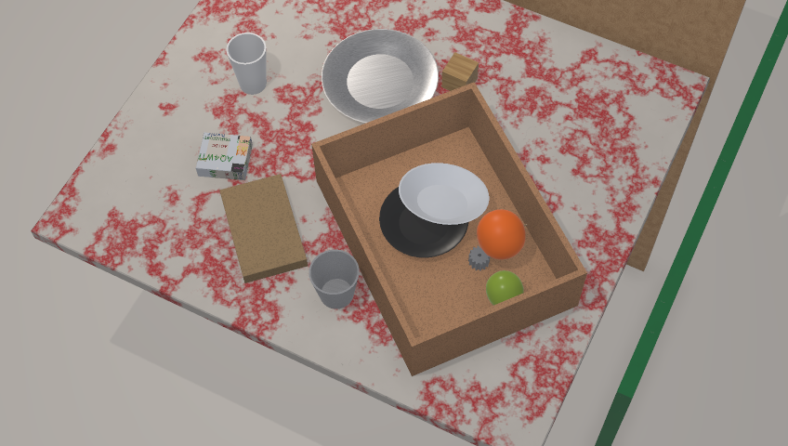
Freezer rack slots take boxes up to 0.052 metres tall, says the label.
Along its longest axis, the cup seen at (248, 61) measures 0.11 metres.
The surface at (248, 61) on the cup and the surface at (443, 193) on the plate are 0.45 metres apart.
